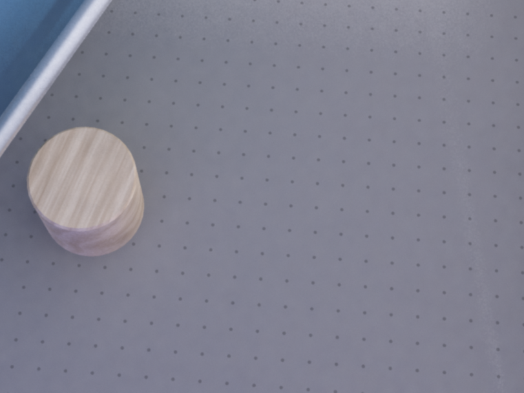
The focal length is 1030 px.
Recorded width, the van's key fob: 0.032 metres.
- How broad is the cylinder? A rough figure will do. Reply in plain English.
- The true width of the cylinder is 0.05 metres.
